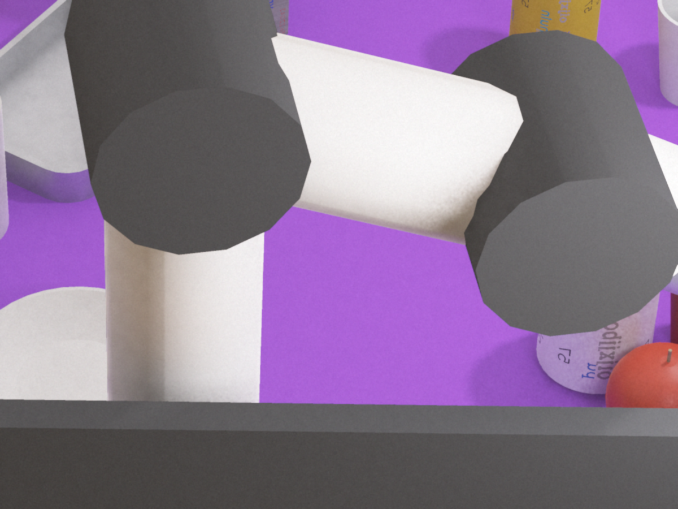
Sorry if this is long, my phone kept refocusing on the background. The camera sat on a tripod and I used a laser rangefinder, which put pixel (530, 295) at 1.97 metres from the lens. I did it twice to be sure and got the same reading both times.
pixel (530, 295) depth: 1.97 metres
